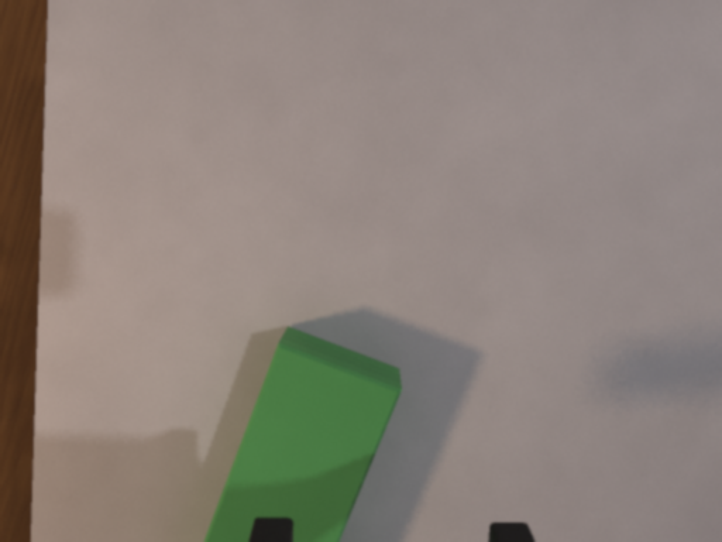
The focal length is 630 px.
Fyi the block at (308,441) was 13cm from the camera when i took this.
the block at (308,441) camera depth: 13cm
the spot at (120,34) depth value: 13cm
